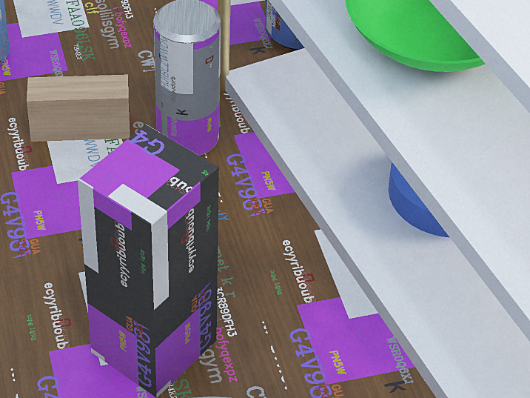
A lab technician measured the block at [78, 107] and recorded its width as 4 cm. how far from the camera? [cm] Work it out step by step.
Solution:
True span = 4.0 cm (from the question)
Edges: (77, 76), (79, 139)
Apparent span = √((79 − 77)² + (139 − 76)²) = 63 px
Focal length ≈ 1500 px
Distance = focal length × true span / apparent span = 1500 × 4.0 / 63 = 95.2 cm
